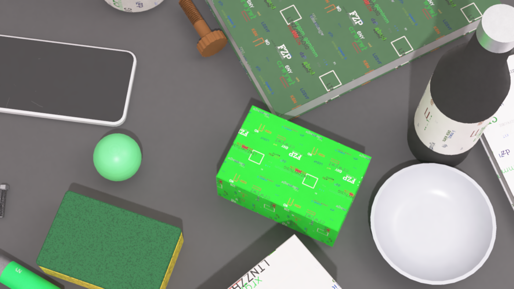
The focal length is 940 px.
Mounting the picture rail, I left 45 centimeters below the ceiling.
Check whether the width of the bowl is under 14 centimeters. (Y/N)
Y
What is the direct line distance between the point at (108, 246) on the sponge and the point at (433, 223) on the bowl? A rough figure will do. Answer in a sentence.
Measured point to point, the point at (108, 246) on the sponge and the point at (433, 223) on the bowl are 29 centimeters apart.
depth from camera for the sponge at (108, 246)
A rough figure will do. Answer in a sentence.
The z-distance from the camera to the sponge at (108, 246) is 79 centimeters.
